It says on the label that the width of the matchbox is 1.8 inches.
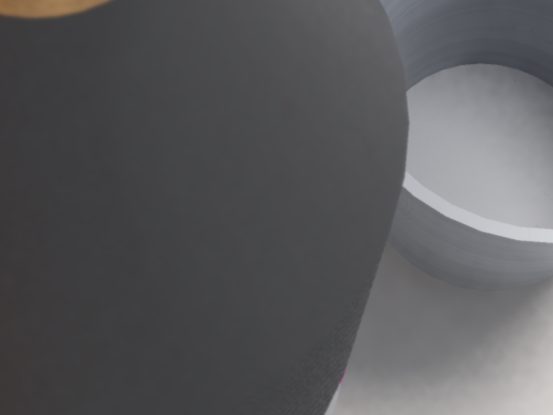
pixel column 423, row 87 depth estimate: 19.6 inches.
